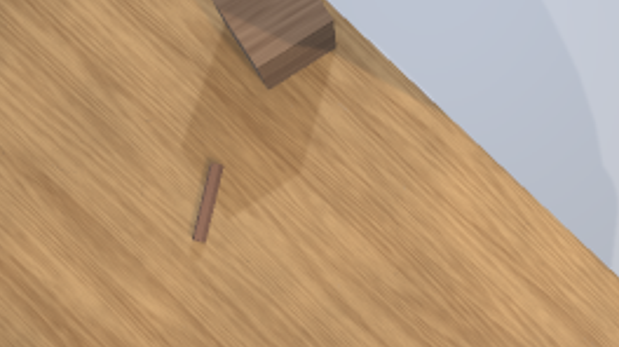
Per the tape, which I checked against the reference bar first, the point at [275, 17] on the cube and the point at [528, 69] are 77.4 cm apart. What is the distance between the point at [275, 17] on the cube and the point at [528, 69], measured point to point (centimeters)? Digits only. 77.4
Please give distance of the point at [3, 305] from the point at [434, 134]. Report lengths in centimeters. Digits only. 15.5
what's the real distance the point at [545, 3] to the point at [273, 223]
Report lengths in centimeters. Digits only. 80.8
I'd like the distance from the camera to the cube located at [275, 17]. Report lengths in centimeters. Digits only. 22.2
